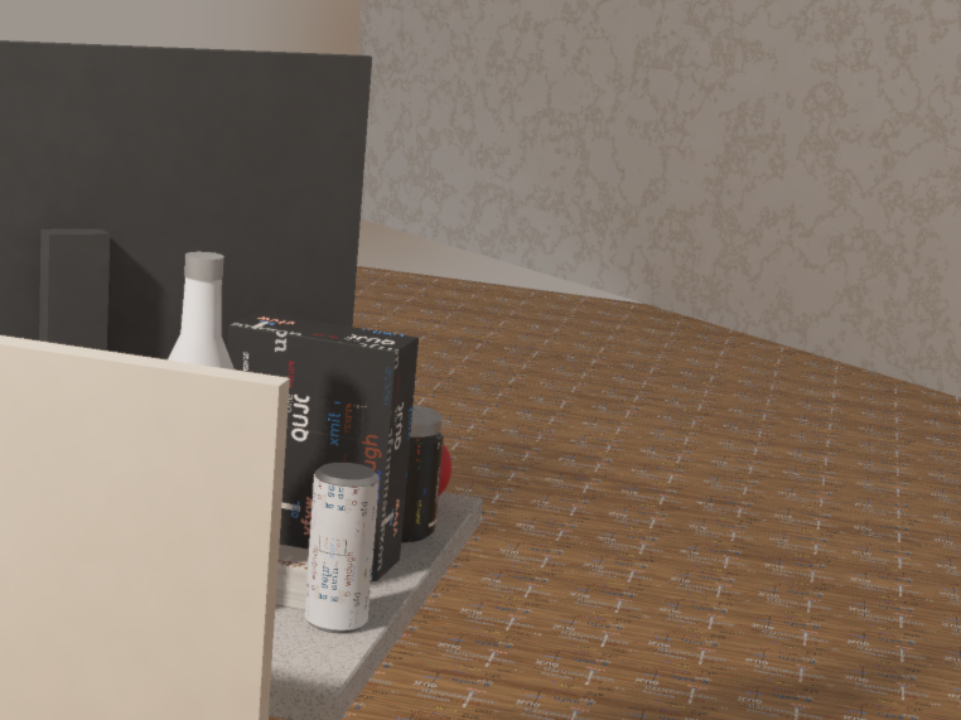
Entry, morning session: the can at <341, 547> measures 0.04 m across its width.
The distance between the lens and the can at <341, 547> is 1.1 m.
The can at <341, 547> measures 0.04 m across.
